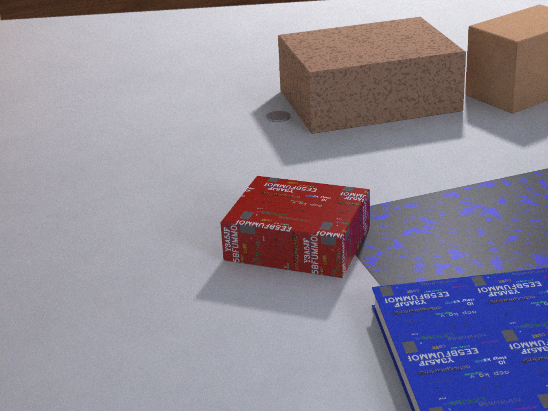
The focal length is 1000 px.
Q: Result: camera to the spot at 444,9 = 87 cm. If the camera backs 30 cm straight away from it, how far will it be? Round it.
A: 117 cm
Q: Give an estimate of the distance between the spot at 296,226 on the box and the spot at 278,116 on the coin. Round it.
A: About 19 cm
